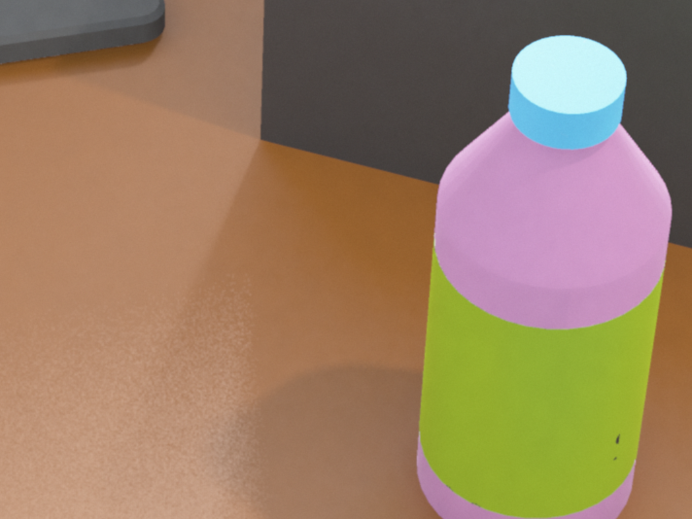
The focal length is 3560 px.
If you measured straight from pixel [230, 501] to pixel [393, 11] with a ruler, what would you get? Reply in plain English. 6.4 in or so.
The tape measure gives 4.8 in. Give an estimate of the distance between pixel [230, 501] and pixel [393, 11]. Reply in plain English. That's given as 4.8 in.
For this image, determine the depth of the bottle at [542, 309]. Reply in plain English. The camera is 28.4 in from the bottle at [542, 309].
